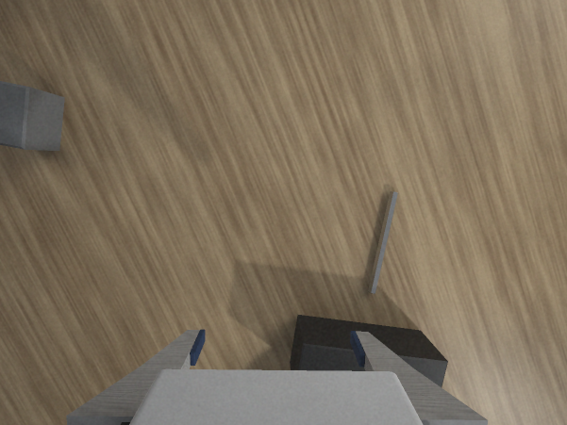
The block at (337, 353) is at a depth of 21.2 cm.
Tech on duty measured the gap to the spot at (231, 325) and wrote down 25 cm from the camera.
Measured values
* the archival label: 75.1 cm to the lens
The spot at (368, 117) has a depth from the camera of 23.1 cm.
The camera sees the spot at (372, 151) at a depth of 23.5 cm.
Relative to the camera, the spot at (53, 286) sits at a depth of 24 cm.
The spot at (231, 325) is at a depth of 25 cm.
